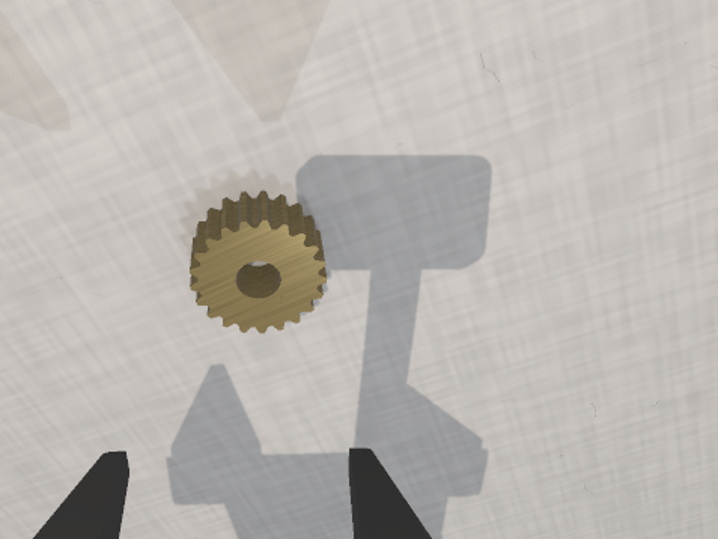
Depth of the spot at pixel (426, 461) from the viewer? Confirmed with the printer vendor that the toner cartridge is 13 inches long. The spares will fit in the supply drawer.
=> 11.3 inches.
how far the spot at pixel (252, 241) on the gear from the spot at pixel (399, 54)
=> 2.4 inches.
